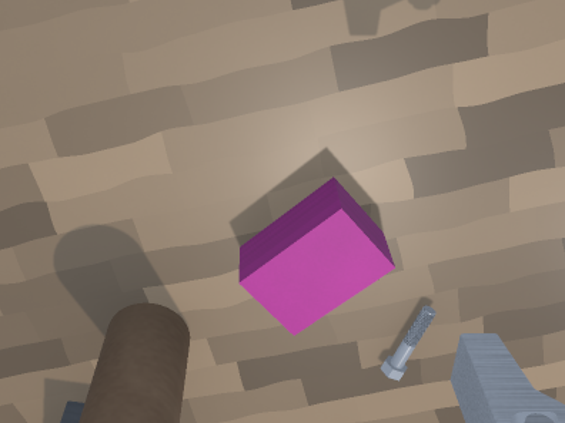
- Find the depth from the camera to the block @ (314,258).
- Roughly 20.3 centimetres.
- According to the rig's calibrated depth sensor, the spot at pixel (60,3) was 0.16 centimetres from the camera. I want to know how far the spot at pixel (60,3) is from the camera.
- I think there's been a mix-up: it looks like 18.7 centimetres, not 0.16 centimetres.
